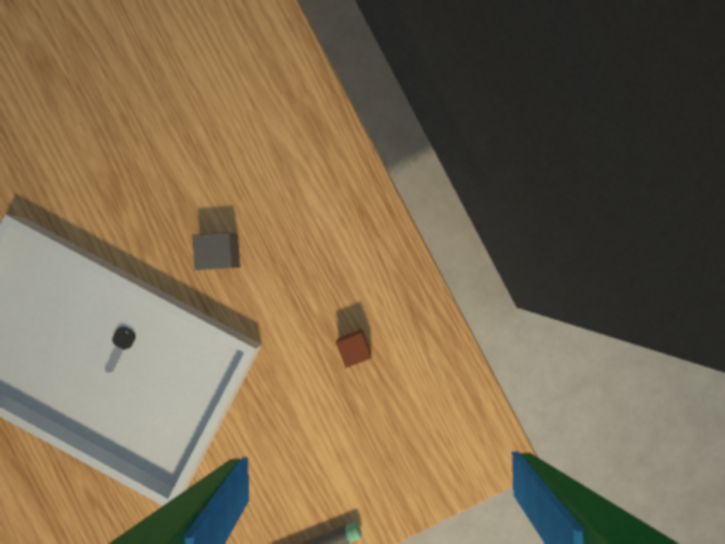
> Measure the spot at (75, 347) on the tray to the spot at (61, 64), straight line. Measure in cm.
26.1 cm.
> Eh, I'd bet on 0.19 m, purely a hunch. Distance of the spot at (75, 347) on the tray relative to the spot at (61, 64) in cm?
26.1 cm.
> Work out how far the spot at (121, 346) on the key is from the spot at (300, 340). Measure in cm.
16.4 cm.
